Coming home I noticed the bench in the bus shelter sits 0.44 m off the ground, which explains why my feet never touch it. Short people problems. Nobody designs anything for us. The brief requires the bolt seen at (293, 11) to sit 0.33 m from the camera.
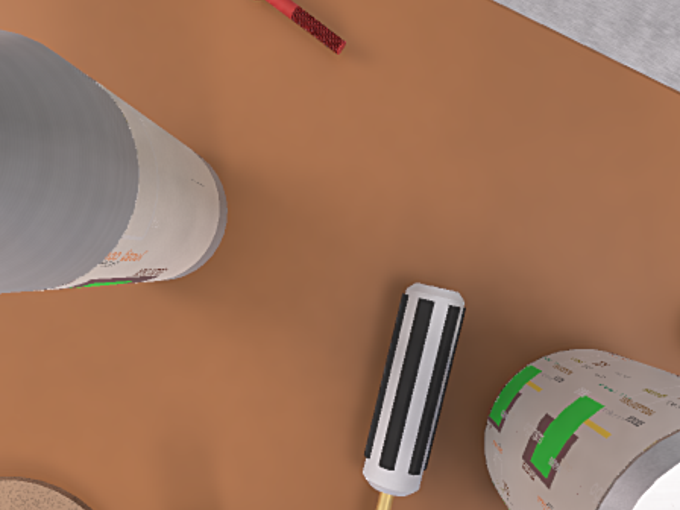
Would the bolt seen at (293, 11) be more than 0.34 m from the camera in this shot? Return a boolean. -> false
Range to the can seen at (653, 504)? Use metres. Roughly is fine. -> 0.13 m
